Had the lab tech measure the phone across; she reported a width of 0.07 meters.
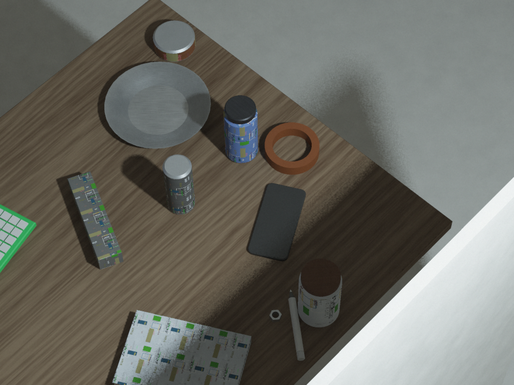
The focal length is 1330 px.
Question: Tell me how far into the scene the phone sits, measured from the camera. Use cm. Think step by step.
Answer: Actual size ≈ 7.0 cm, as given
Opposite edges: (257, 216), (296, 227)
Size in pixels = √((296 - 257)² + (227 - 216)²) = 41 px
Depth = focal length × actual size / size in pixels = 1330 × 7.0 / 41 = 227.1 cm
